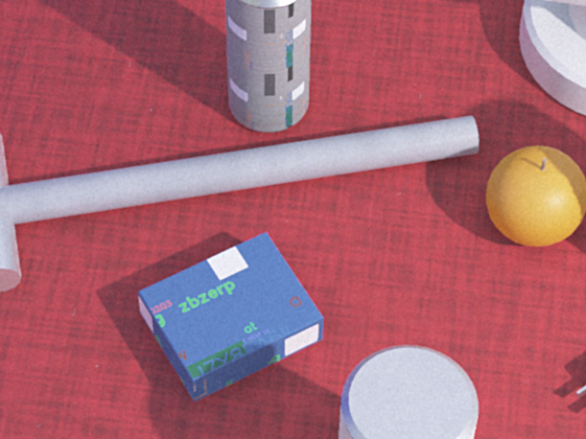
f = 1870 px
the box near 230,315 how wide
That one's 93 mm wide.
93 mm
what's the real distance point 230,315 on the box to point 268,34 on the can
174 mm
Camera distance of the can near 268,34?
1144 mm
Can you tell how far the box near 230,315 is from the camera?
1130 mm
